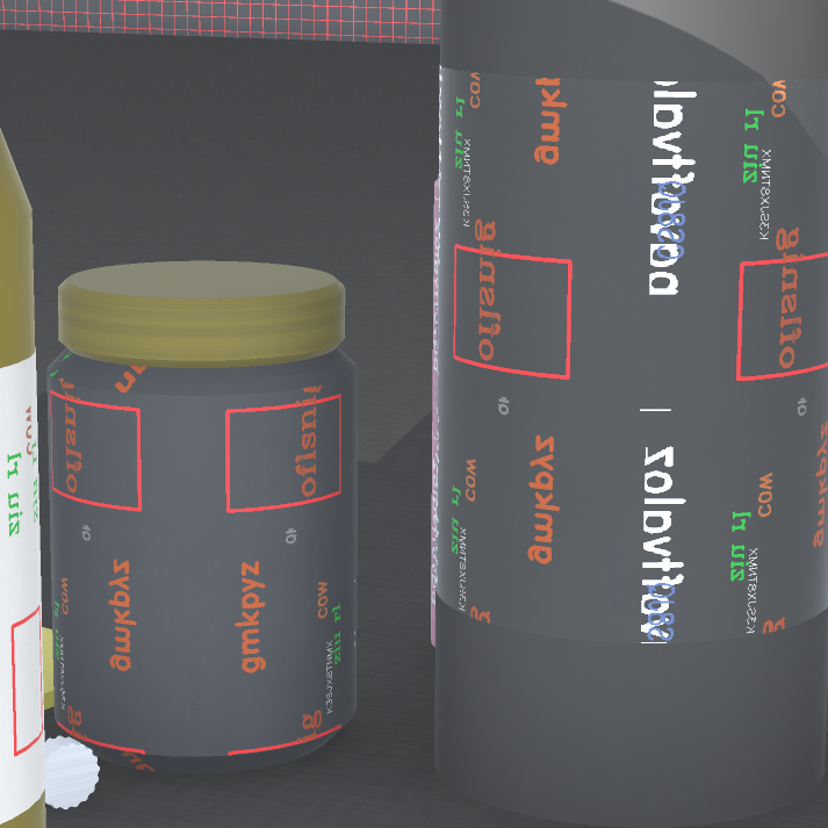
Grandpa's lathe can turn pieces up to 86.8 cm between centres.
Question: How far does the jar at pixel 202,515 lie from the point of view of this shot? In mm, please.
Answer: 544 mm.

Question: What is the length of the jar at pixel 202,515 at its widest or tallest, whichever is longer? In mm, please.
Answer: 117 mm.

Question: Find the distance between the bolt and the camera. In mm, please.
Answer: 537 mm.

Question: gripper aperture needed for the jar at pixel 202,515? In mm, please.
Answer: 67 mm.

